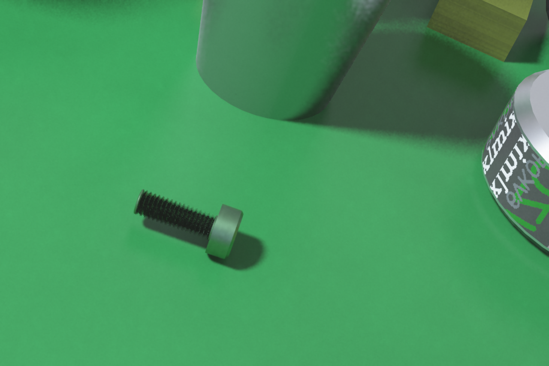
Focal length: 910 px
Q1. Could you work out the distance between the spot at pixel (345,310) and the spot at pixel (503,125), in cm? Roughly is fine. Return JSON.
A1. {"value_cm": 10}

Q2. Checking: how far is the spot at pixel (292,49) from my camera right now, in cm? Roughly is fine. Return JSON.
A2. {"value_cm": 30}

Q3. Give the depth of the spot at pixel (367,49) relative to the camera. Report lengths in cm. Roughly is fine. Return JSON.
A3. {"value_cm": 38}

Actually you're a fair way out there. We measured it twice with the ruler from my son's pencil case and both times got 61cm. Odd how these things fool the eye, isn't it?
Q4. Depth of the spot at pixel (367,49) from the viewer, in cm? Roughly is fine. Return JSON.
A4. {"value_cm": 61}

